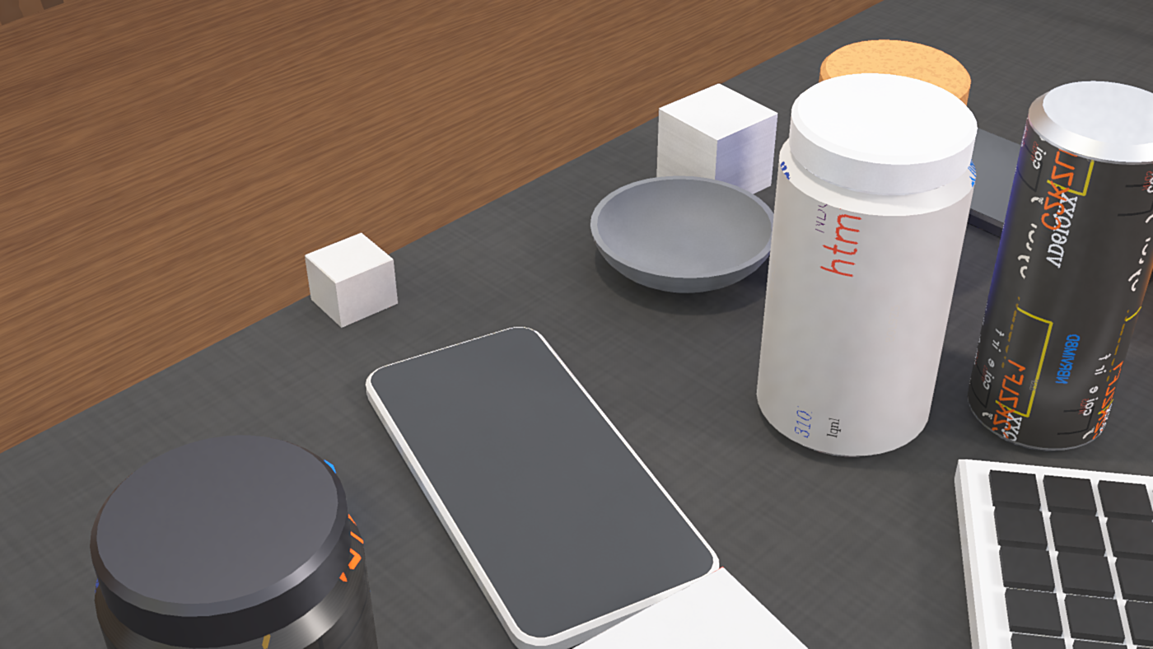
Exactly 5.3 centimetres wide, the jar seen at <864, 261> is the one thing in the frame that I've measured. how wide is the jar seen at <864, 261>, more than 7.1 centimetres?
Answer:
no
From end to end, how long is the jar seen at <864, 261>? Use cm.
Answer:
roughly 11.4 centimetres
